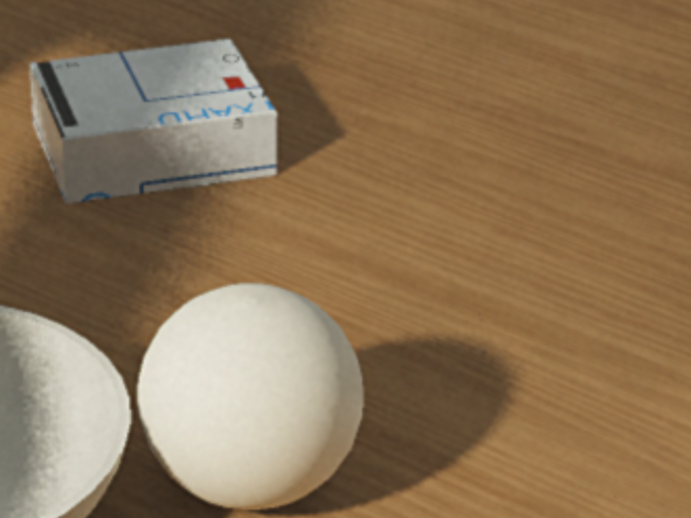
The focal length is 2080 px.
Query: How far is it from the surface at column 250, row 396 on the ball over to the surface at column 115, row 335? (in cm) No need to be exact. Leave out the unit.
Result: 13
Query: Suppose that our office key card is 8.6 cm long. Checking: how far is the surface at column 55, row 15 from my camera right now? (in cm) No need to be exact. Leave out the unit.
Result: 92
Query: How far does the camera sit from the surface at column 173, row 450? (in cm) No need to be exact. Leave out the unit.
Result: 60
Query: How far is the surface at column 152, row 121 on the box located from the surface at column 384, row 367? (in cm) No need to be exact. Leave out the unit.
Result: 15
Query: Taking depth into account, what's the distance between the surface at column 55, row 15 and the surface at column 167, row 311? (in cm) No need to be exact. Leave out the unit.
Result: 25
